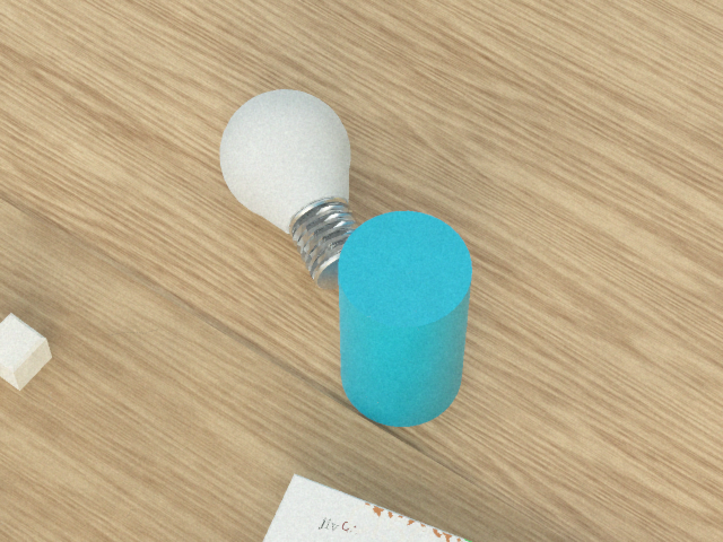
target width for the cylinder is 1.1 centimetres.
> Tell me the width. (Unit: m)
0.045 metres
